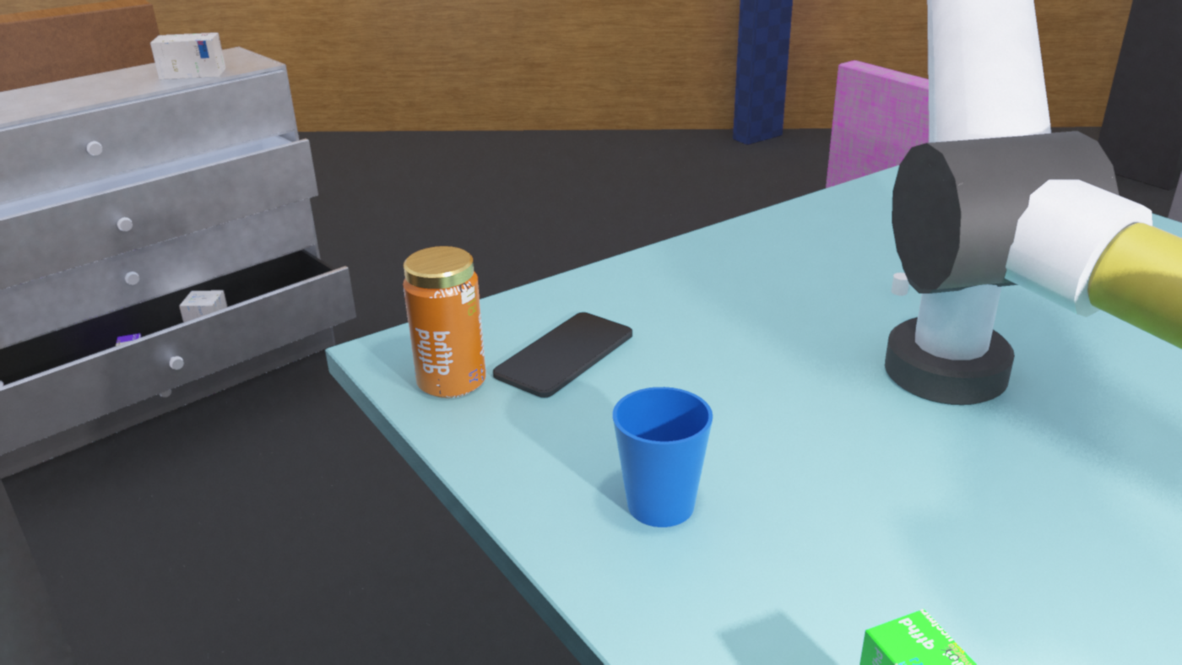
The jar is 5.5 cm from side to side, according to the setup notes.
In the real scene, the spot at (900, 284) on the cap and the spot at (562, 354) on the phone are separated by 33.2 cm, point to point.
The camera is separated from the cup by 60.7 cm.
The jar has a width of 5.5 cm.
